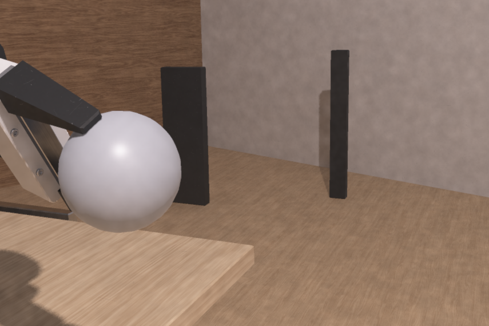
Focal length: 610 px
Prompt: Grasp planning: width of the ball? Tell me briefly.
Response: Somewhere near 6.4 centimeters.

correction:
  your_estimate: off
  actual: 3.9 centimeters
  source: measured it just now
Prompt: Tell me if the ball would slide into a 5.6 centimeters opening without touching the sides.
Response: yes

